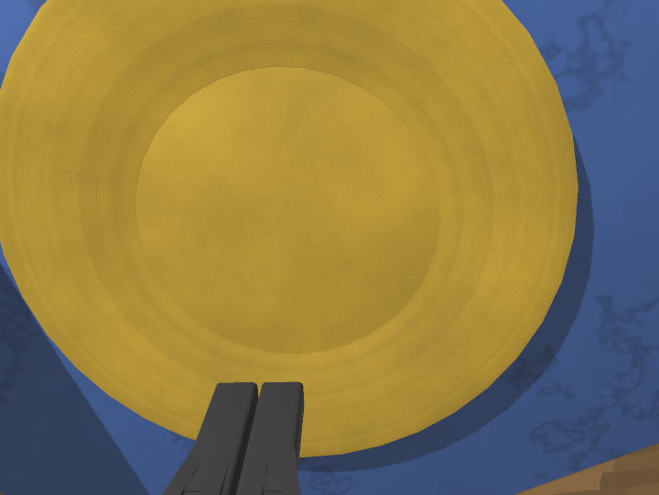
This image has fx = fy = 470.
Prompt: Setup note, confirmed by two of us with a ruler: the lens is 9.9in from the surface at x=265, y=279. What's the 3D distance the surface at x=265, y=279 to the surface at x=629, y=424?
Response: 9.6in

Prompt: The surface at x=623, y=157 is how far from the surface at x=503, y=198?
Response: 2.5in

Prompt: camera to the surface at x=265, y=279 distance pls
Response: 9.9in

